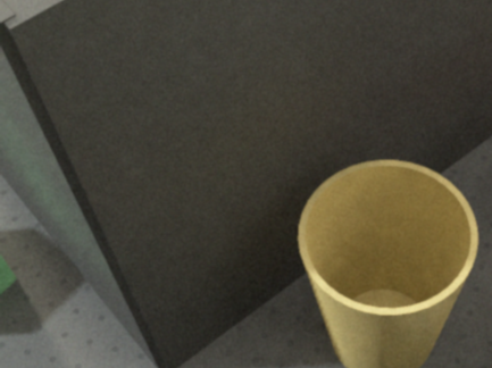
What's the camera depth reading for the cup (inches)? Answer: 19.1
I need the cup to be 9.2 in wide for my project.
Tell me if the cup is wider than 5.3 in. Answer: Nope.
